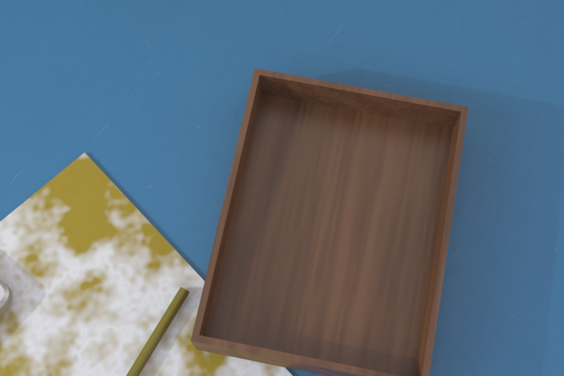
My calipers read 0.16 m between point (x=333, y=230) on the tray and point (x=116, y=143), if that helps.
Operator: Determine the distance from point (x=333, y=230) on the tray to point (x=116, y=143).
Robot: 0.16 m.
